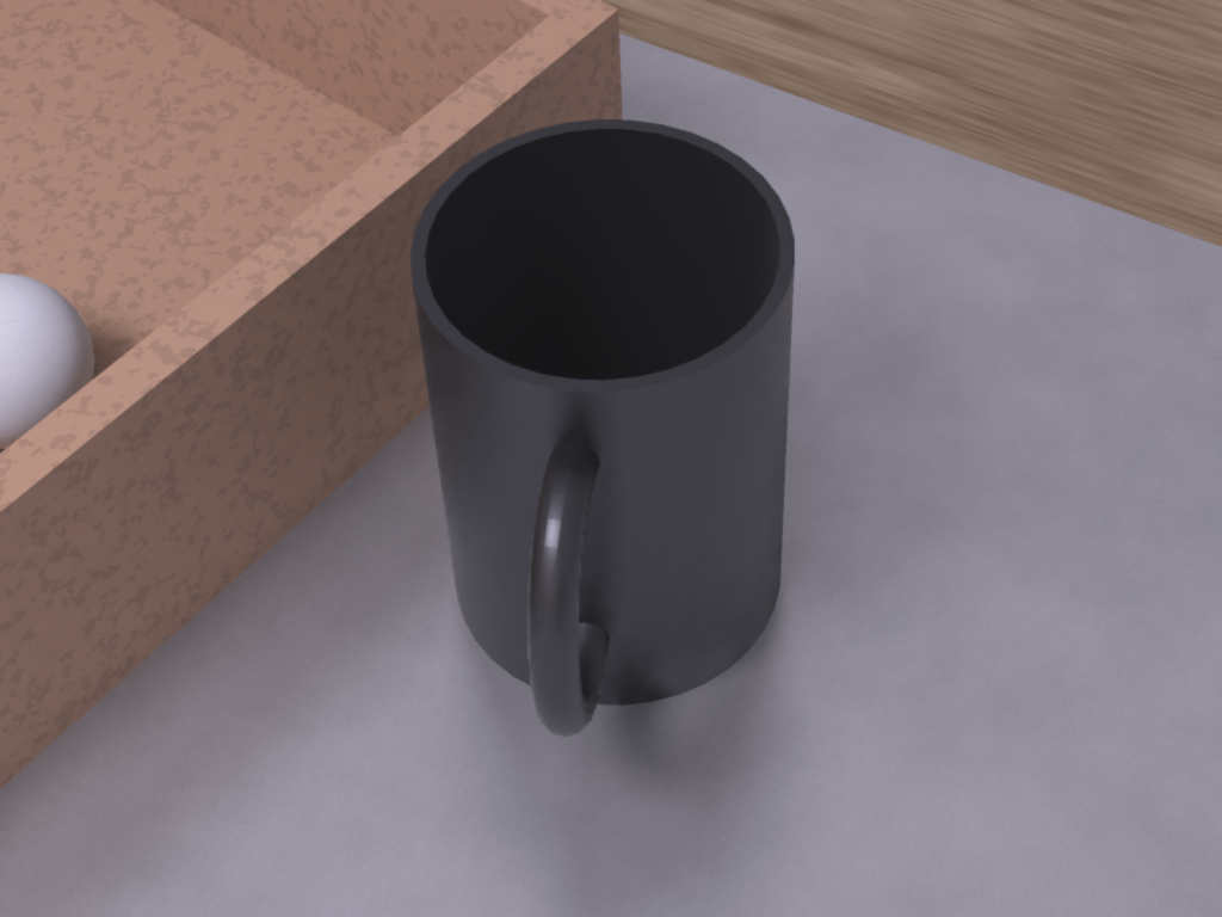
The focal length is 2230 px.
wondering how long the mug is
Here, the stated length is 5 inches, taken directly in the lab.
5 inches end to end.
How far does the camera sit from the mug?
It's 16.8 inches away.
